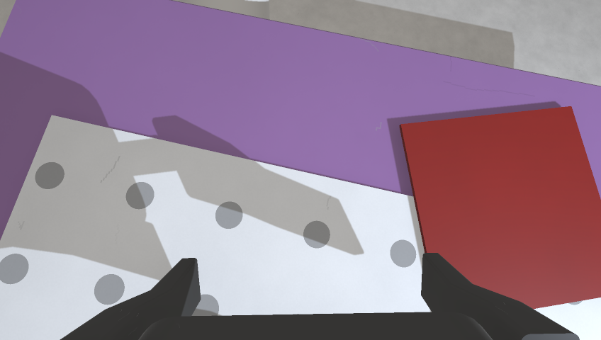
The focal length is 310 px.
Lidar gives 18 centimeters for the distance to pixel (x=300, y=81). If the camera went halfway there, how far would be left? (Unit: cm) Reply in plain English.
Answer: Going by the figure you gave, it's 9 centimeters.
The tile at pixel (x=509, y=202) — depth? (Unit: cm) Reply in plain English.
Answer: The depth is 17 centimeters.
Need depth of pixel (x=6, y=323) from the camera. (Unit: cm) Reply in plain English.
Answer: It's 14.4 centimeters away.
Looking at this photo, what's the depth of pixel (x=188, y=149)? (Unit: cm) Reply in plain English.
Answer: That's 16.6 centimeters.
